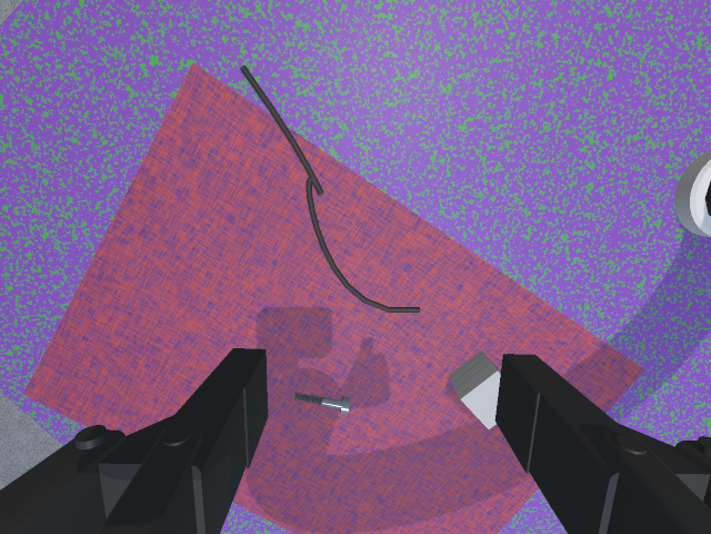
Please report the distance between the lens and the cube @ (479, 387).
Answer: 36.9 cm.
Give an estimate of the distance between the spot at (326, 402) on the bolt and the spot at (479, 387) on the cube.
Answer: 16.4 cm.
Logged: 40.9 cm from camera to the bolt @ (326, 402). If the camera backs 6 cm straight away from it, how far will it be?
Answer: 46.9 cm.
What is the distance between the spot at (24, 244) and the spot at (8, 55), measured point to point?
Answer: 17.8 cm.
